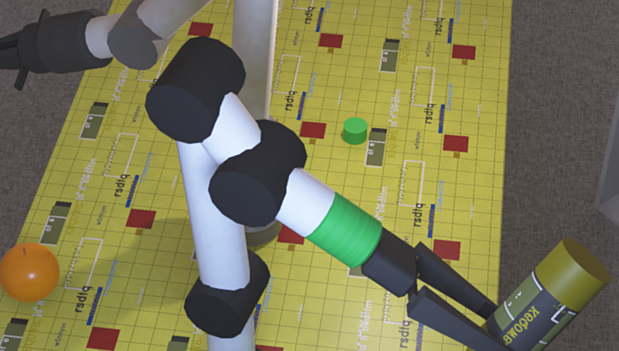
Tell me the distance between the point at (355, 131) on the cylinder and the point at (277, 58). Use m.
0.22 m

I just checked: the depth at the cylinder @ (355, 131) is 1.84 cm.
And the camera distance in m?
1.84 cm can't be right. It looks like about 1.84 m.

